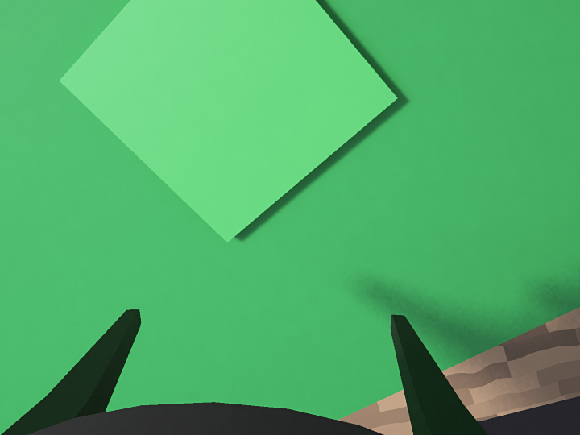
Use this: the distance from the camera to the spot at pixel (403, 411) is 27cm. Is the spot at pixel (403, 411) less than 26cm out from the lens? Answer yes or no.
no

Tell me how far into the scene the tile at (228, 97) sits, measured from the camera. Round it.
21cm

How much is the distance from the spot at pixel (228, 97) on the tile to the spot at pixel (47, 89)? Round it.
7cm

